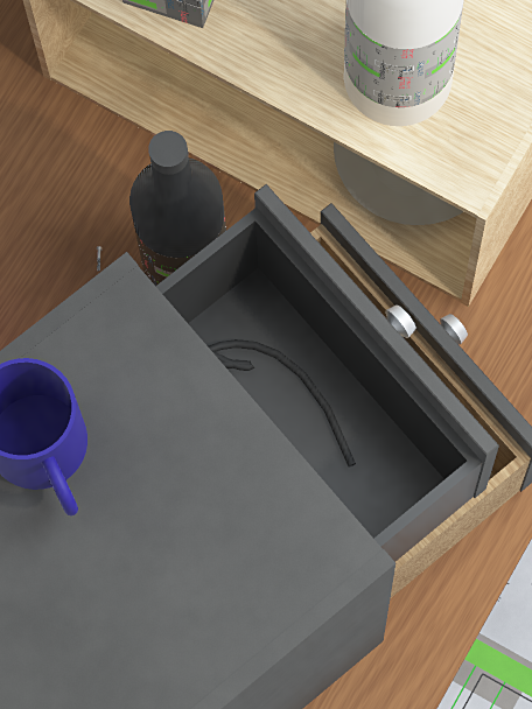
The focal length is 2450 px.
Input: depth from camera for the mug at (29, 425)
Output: 5.9 feet.
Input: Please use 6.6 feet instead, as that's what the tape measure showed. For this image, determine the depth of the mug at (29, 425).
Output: 6.6 feet.
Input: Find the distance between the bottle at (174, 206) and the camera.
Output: 7.2 feet.
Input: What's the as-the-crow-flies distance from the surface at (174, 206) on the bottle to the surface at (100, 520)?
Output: 1.1 feet.
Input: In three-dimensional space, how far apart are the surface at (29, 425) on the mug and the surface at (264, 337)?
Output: 1 foot.
